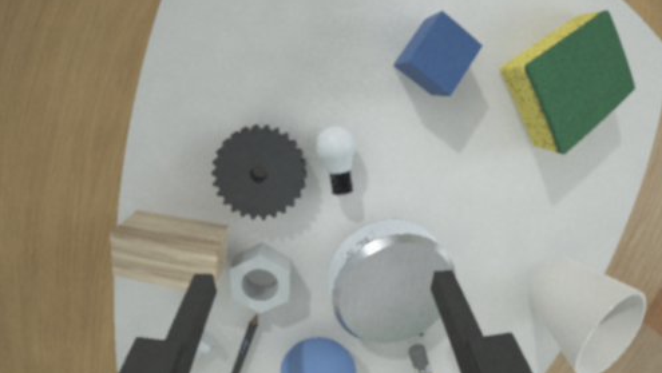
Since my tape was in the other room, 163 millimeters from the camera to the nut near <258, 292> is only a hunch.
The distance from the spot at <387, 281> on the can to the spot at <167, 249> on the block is 132 millimeters.
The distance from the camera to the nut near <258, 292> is 228 millimeters.
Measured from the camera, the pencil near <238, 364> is 247 millimeters away.
